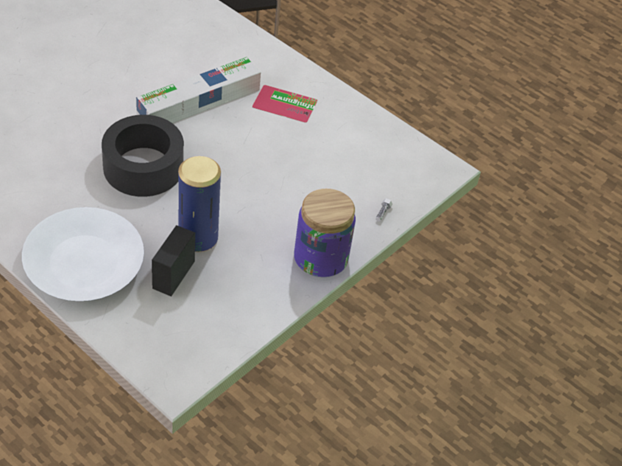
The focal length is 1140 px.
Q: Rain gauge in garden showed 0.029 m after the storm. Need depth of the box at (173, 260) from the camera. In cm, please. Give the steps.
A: True size ≈ 8.9 cm
Opposite edges: (153, 289), (192, 231)
Size in pixels = sqrt((192 - 153)^2 + (289 - 231)^2) = 70 px
Distance from the camera = focal length * true size / size in pixels = 1140 * 8.9 / 70 = 144.9 cm
